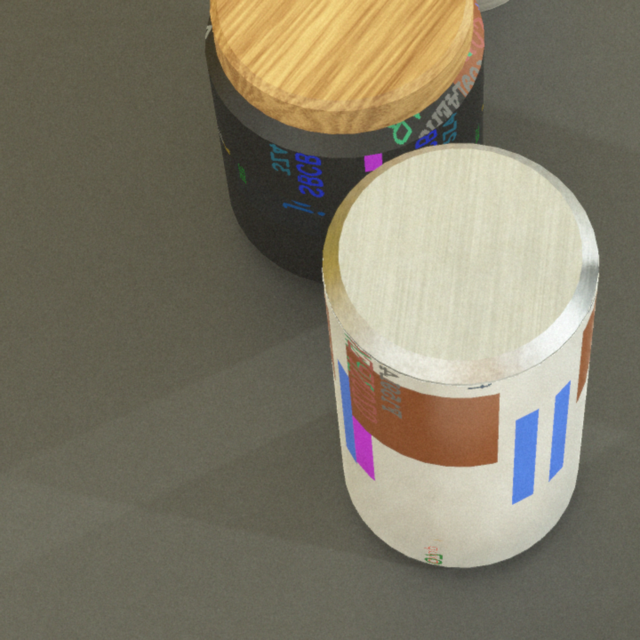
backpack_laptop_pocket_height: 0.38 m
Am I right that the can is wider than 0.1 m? no
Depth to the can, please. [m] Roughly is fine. 0.55
